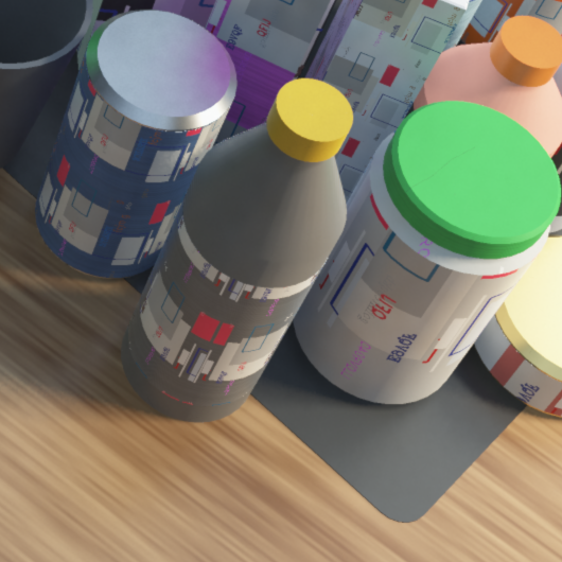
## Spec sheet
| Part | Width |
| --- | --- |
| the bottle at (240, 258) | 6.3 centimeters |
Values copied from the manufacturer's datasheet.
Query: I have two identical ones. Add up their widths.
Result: 12.6 centimeters
